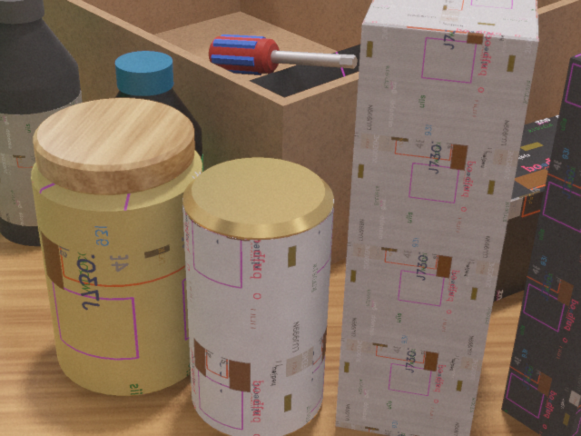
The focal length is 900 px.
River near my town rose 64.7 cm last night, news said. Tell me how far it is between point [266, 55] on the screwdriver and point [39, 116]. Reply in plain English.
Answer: Between point [266, 55] on the screwdriver and point [39, 116], the distance is 19.9 cm.
